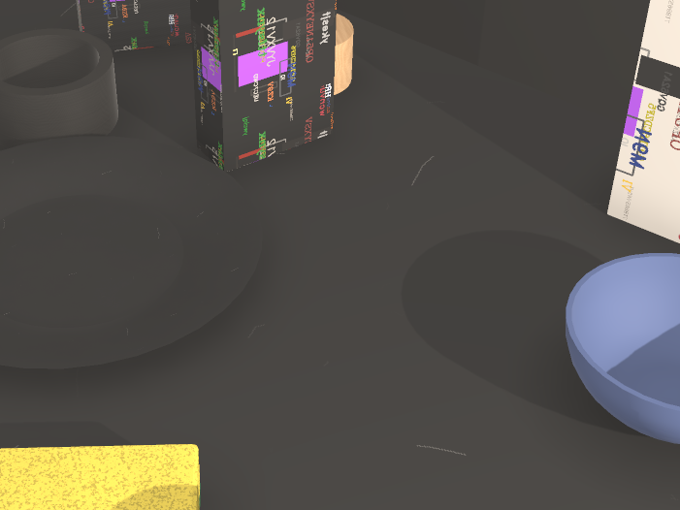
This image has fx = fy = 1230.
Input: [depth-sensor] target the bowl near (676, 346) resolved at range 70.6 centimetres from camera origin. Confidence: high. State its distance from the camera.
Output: 70.6 centimetres.
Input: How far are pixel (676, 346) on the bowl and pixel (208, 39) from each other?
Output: 34.5 centimetres.
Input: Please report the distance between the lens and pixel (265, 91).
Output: 82.1 centimetres.
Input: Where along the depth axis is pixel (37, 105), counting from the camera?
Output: 82.6 centimetres.
